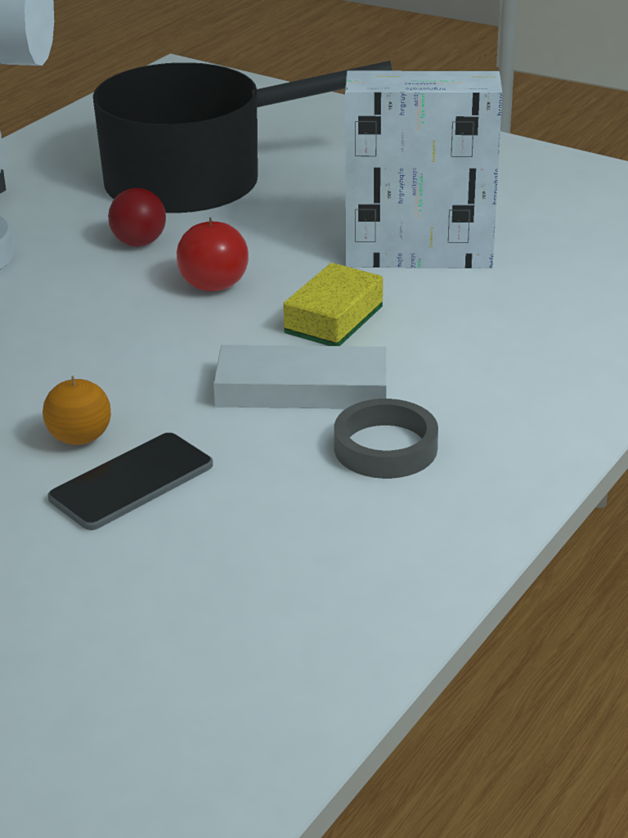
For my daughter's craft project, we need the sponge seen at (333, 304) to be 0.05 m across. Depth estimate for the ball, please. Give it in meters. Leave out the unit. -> 1.76
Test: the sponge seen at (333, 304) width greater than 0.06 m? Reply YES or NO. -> YES
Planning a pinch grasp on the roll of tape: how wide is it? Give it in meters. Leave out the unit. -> 0.09
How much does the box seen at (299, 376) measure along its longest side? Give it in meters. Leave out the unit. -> 0.17
